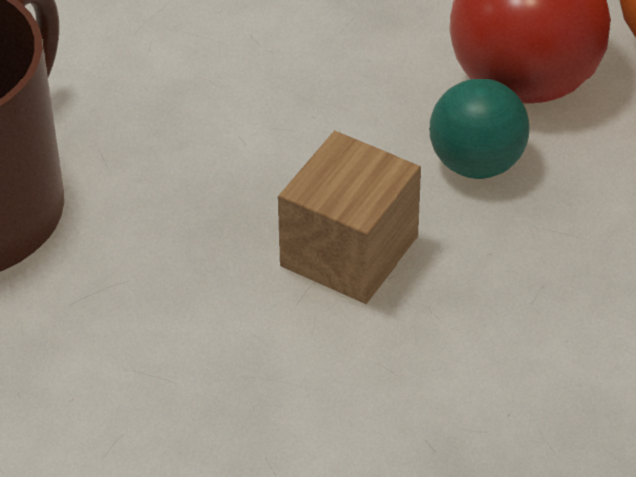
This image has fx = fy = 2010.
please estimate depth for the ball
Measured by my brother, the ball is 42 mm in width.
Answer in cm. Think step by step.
Actual size ≈ 4.2 cm (your figure)
Opposite edges: (444, 93), (514, 163)
Apparent size = sqrt((514 - 444)^2 + (163 - 93)^2) = 99 px
Distance = focal length * actual size / apparent size = 2010 * 4.2 / 99 = 85.3 cm
